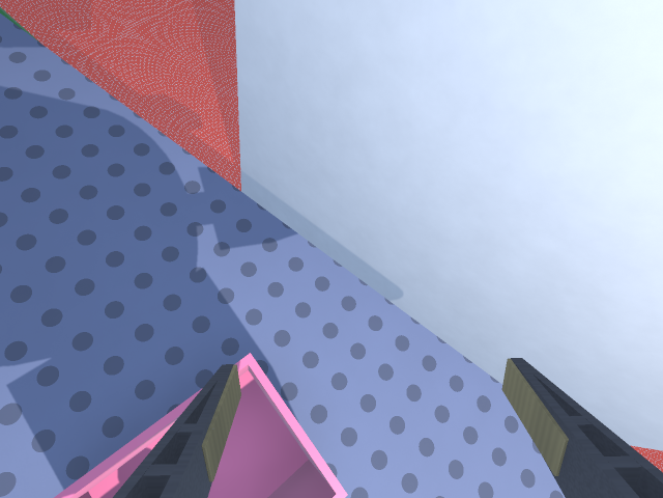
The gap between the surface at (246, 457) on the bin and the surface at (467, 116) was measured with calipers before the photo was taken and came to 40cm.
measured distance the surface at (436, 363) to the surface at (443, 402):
2.4cm
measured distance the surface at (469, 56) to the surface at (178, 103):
100cm
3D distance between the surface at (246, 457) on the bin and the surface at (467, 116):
40cm
